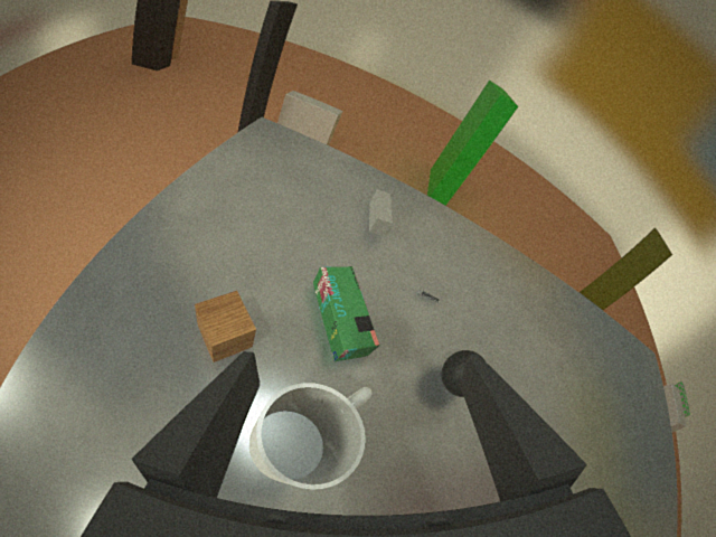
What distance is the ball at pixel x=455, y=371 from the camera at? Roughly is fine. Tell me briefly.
Approximately 0.31 m.

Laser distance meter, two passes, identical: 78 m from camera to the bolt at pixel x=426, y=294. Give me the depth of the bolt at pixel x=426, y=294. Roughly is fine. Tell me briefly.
78 m can't be right. It looks like about 0.42 m.

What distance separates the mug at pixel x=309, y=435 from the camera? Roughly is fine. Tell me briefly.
It's 0.25 m away.

